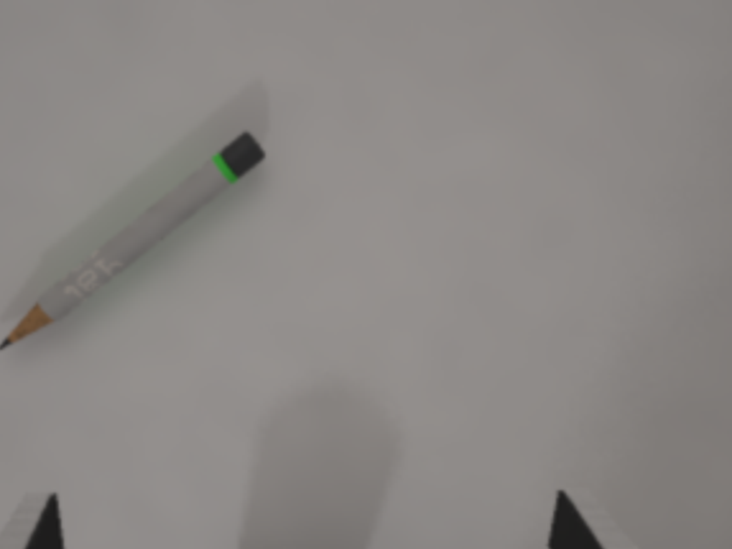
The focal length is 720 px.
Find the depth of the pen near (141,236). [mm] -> It's about 236mm away.
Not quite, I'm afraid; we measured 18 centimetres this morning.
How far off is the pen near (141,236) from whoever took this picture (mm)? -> It's 180mm, as stated.
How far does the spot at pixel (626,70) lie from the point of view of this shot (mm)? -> 196mm.
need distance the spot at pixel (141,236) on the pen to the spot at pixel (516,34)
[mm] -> I get 106mm.
